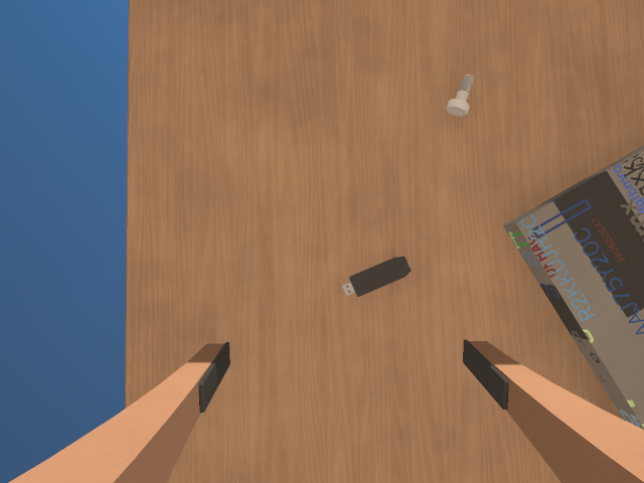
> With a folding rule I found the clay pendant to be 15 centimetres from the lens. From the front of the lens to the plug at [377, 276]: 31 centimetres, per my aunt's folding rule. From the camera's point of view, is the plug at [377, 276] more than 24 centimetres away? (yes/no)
yes
